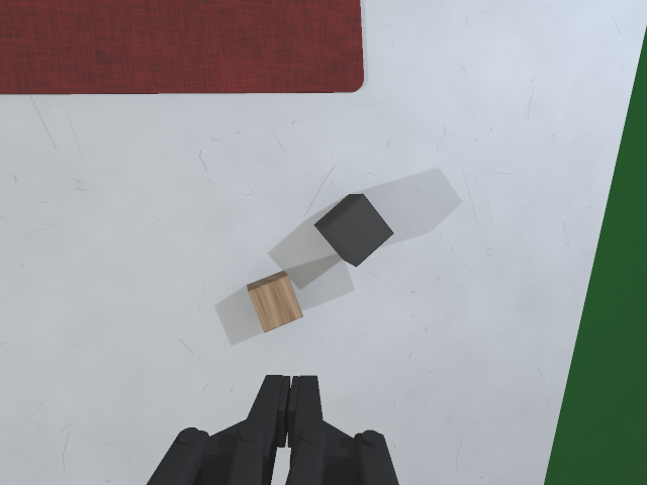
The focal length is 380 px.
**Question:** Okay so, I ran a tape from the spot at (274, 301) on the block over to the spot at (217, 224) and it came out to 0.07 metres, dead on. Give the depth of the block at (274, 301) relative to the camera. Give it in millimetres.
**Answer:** about 273mm

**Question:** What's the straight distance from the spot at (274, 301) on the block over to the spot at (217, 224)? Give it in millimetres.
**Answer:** 70mm

